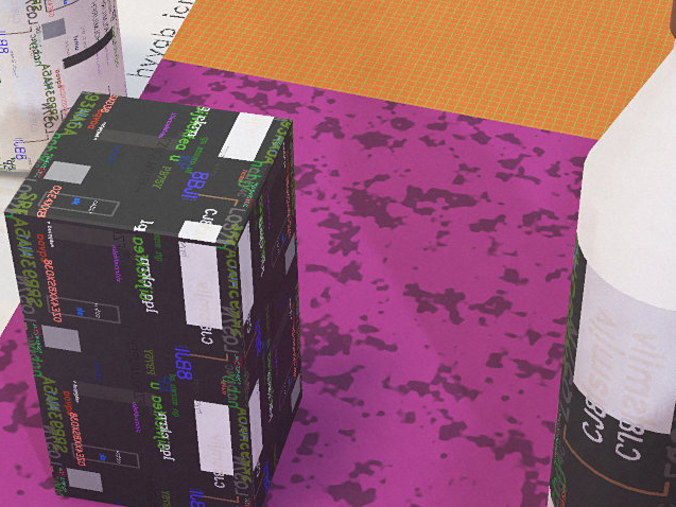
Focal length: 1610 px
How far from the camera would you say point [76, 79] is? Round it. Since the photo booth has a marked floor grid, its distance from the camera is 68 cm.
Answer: 68 cm.
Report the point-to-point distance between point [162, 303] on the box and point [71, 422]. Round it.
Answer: About 7 cm.
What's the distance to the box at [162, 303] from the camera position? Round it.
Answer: About 49 cm.
